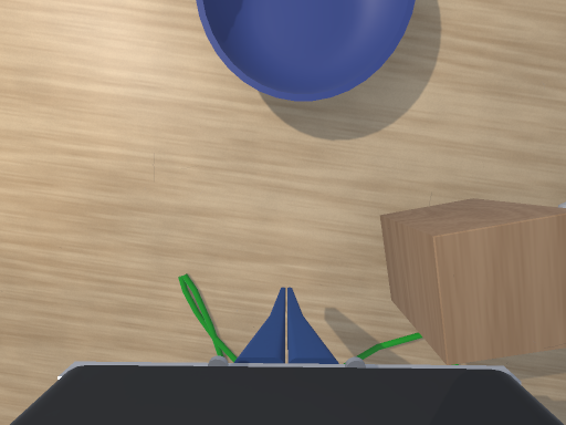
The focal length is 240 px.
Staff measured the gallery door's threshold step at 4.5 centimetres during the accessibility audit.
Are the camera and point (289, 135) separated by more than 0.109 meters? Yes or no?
yes

